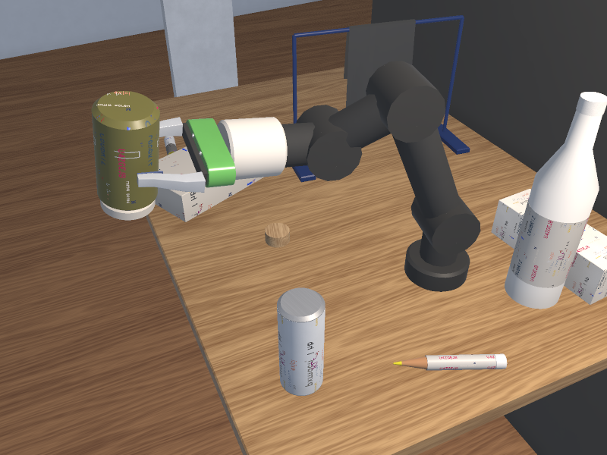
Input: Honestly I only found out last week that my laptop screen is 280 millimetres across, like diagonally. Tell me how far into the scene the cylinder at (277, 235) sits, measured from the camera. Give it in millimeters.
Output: about 904 millimetres
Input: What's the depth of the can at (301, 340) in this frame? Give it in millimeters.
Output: about 622 millimetres
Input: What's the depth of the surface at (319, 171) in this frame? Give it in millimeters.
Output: about 716 millimetres
